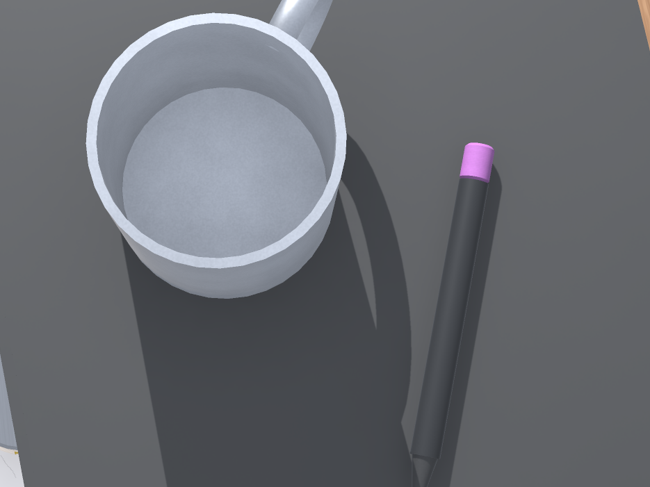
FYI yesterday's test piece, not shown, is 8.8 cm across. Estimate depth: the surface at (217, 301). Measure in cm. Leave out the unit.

53.9

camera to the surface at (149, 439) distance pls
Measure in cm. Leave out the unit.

53.2

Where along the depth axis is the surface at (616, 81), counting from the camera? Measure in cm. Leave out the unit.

55.5

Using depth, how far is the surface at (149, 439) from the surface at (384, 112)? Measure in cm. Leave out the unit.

13.9

